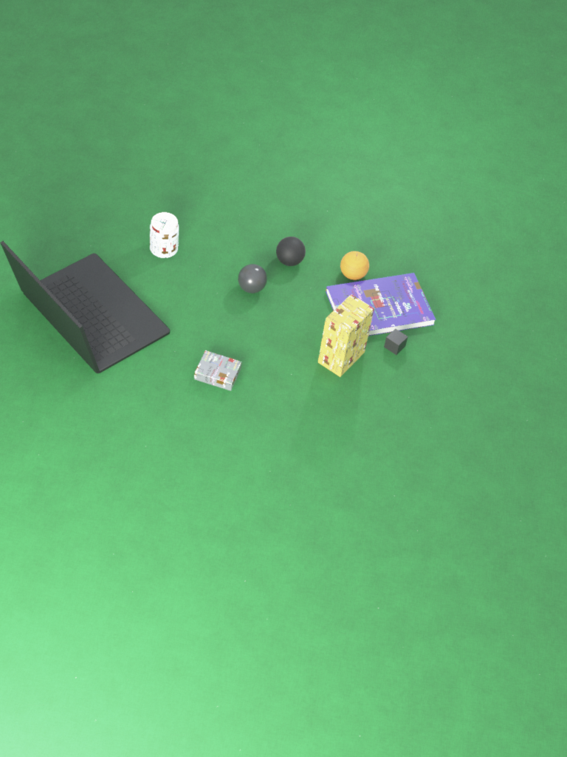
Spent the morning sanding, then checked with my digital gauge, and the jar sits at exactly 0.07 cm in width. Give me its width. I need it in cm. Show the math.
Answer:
0.07 cm can't be right, so I'll go by the picture.
Distance: about 308.7 cm
Endpoints: (150, 235), (178, 235)
Apparent span = 178 - 150 = 28 px
Focal length: about 1260 px
Real span = distance * apparent span / focal length = 308.7 * 28 / 1260 = 6.9 cm
